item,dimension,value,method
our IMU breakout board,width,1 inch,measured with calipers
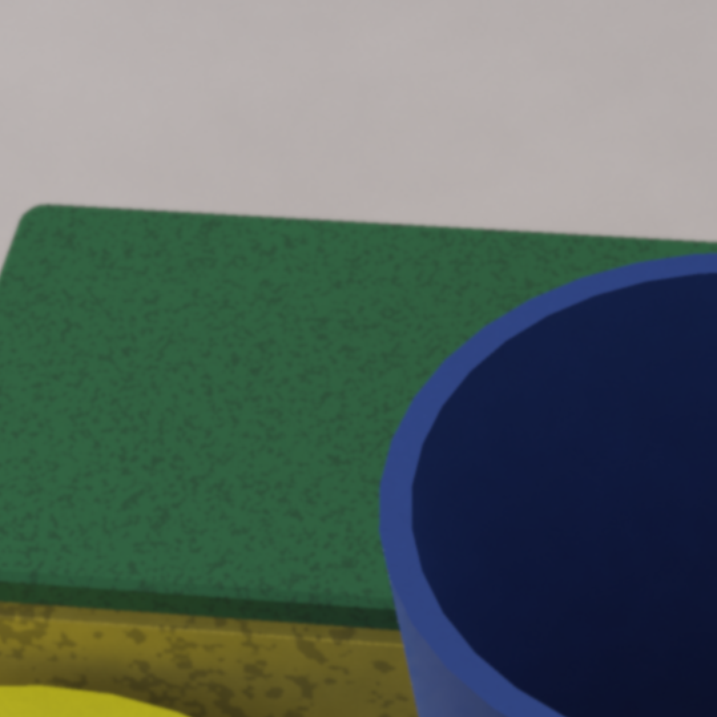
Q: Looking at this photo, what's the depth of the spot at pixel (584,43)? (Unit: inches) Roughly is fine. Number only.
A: 20
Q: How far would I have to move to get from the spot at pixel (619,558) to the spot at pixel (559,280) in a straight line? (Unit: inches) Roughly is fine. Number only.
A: 4
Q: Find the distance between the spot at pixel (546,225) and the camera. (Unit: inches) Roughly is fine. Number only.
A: 19
